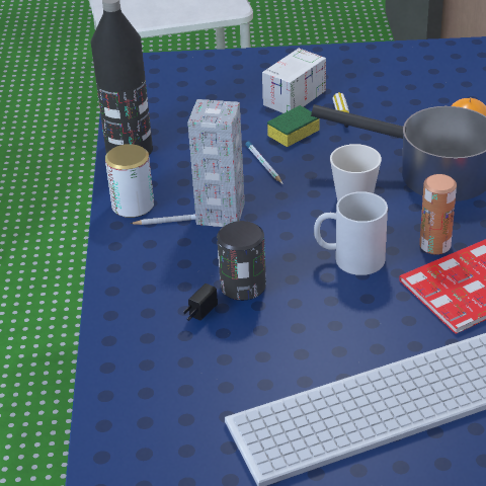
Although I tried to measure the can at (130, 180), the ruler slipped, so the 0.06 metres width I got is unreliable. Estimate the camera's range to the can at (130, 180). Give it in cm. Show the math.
Actual size ~ 7.2 cm
Opposite edges: (108, 183), (150, 177)
Size in pixels = sqrt((150 - 108)**2 + (183 - 177)**2) = 42 px
Focal length ~ 1140 px
Depth = focal length * actual size / size in pixels = 1140 * 7.2 / 42 = 195.4 cm
